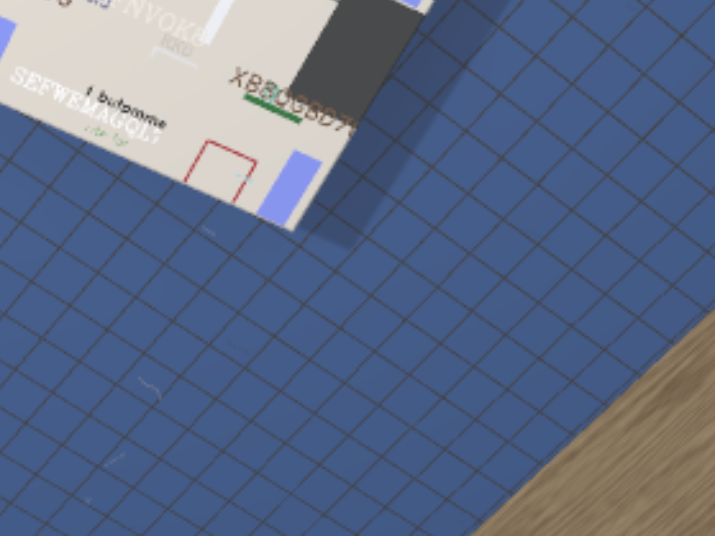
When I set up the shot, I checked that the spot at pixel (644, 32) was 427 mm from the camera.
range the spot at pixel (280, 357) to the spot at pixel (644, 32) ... 132 mm
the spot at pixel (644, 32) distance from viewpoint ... 427 mm
